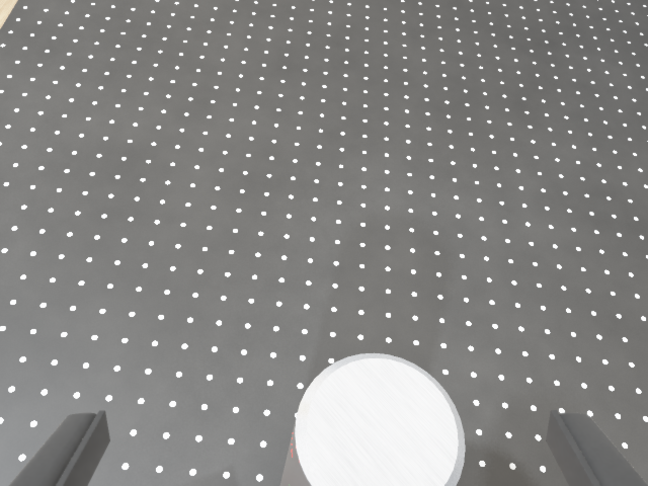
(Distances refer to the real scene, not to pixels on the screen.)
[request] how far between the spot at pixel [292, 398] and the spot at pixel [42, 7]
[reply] Somewhere around 42.4 cm.
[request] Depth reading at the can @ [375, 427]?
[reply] Depth: 22.3 cm.
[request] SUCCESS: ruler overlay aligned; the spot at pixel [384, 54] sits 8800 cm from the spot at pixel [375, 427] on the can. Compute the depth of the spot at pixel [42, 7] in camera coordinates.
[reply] Maybe 53 cm.
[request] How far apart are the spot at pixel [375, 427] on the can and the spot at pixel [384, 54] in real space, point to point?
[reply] Roughly 41 cm. The 8800 cm figure must have the wrong number or unit.
